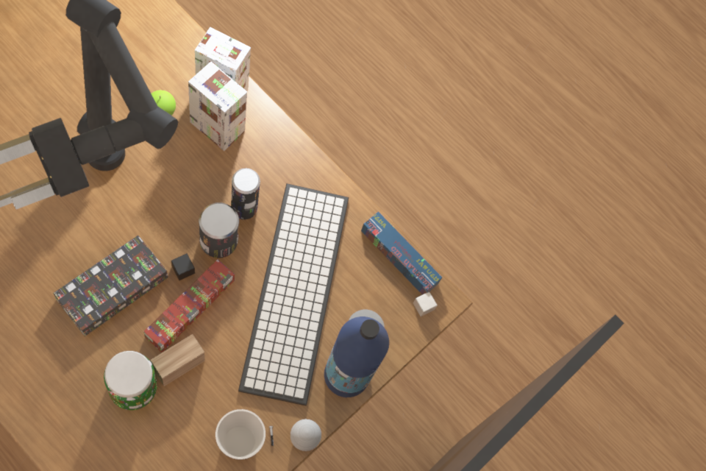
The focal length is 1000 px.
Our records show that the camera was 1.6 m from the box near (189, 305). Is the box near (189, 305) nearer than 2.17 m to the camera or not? yes
